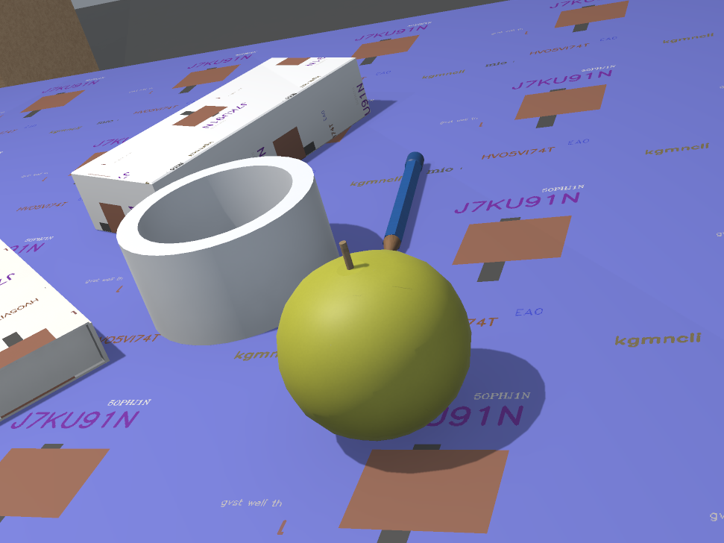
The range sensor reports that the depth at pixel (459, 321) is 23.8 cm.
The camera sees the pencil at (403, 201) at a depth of 35.8 cm.
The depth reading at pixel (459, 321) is 23.8 cm.
